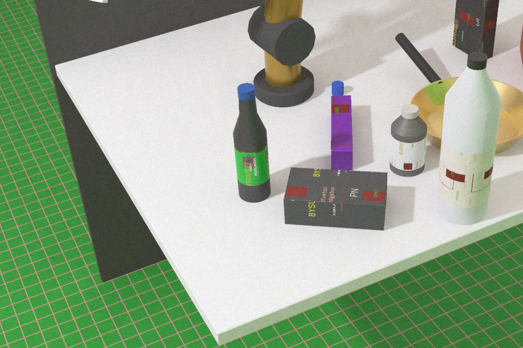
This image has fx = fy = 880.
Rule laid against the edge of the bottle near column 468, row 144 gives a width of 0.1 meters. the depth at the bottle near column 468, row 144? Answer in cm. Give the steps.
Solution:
True span ≈ 10.0 cm (as stated)
Opposite edges: (442, 134), (495, 141)
Apparent span = √((495 - 442)² + (141 - 134)²) = 53 px
Depth = focal length × true span / apparent span = 880 × 10.0 / 53 = 166.0 cm
